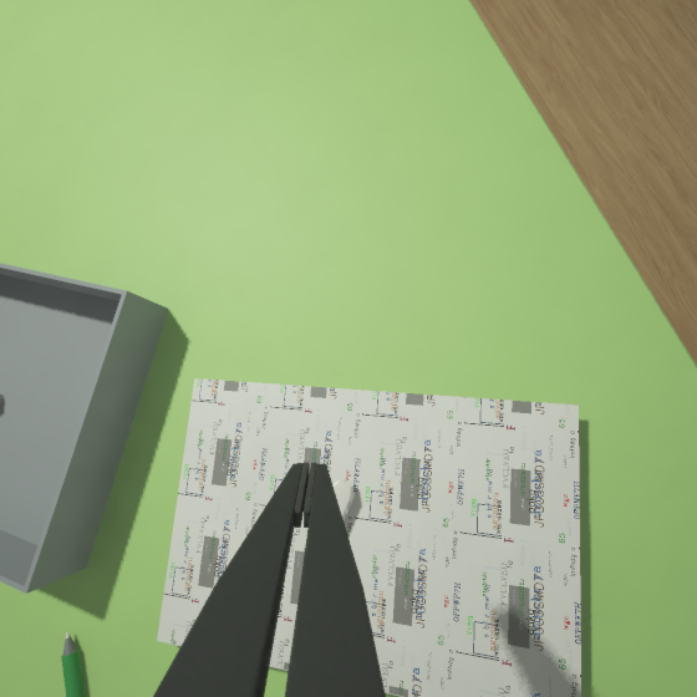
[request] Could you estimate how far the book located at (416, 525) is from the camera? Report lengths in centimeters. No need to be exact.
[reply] 23 cm.
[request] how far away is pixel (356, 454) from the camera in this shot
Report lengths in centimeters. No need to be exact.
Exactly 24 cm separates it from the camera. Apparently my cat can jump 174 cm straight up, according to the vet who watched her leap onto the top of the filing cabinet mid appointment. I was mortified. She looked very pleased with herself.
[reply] 24 cm.
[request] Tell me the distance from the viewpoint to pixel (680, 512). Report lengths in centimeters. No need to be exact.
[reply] 21 cm.
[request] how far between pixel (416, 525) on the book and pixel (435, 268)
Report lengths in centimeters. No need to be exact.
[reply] 16 cm.
